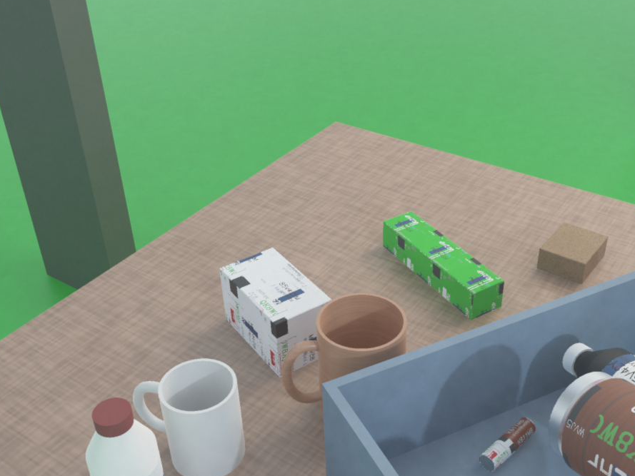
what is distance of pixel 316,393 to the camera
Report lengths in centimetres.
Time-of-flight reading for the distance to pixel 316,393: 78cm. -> 78 cm
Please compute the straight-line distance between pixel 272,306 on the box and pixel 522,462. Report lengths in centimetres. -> approximately 29 cm
